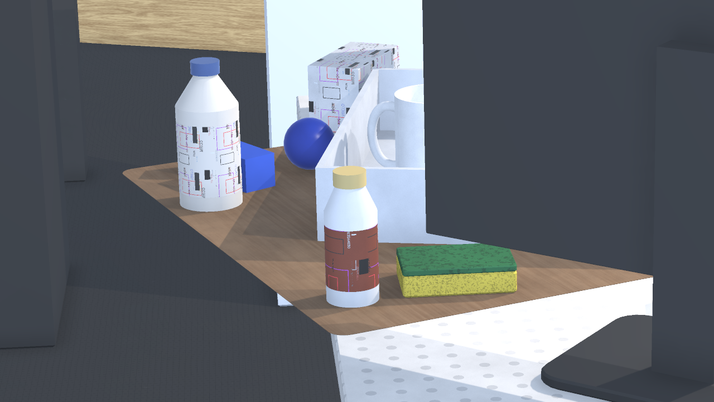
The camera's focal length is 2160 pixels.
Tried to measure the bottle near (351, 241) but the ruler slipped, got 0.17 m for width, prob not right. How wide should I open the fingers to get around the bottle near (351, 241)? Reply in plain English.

The bottle near (351, 241): about 0.05 m.

